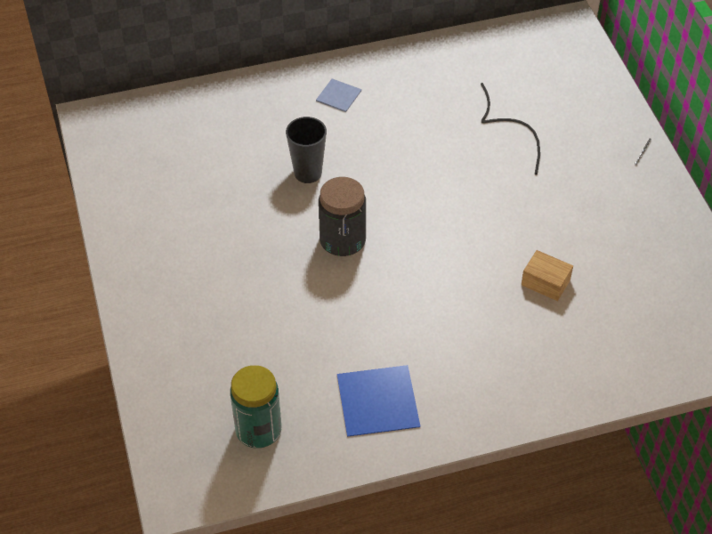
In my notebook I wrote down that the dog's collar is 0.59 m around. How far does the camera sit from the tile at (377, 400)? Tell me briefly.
1.94 m or so.
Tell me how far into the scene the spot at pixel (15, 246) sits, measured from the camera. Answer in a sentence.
I'd say 3.24 m.
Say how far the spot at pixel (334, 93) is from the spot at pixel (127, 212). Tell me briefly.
About 0.43 m apart.
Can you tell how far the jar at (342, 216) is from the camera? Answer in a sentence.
The camera is 2.03 m from the jar at (342, 216).
